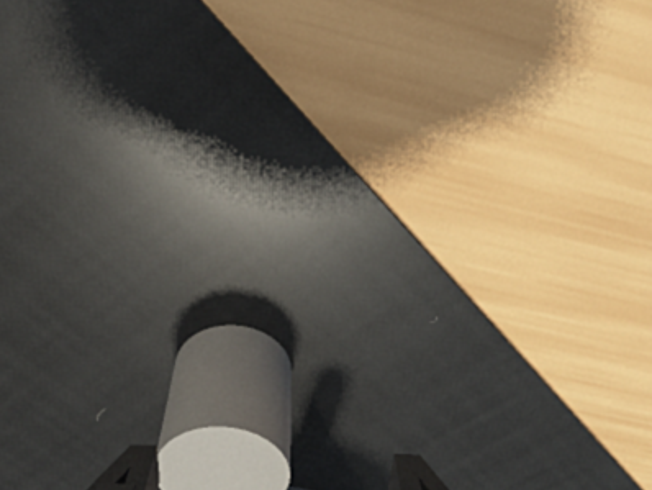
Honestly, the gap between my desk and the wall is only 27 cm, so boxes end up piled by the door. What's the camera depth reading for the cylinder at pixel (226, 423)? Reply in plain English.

The cylinder at pixel (226, 423) has a depth from the camera of 17 cm.

